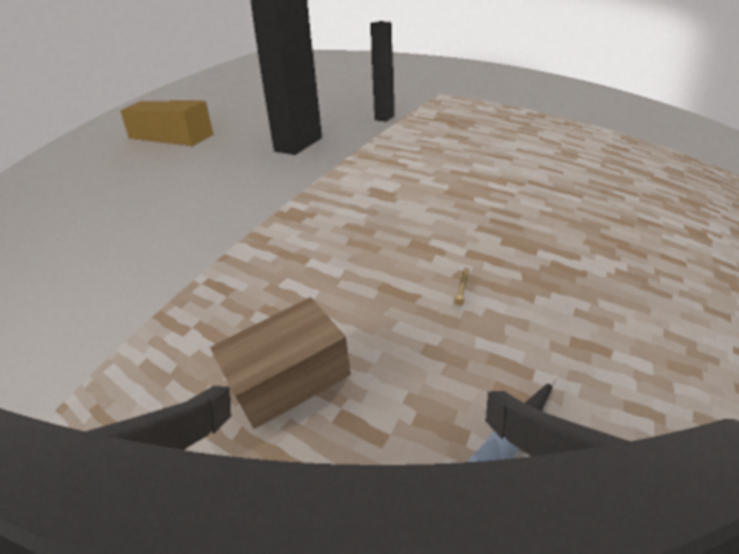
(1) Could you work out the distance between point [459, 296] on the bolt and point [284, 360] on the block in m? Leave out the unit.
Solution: 0.117
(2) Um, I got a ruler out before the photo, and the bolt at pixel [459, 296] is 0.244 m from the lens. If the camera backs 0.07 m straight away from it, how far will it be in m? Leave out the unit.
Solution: 0.314
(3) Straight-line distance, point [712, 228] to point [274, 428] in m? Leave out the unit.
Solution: 0.429
